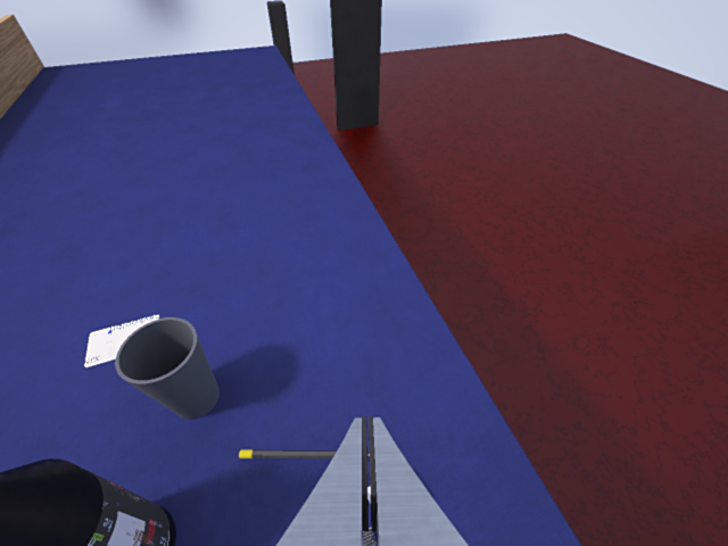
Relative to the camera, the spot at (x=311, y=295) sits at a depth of 20 in.
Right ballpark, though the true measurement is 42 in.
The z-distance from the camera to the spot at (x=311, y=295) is 42 in.
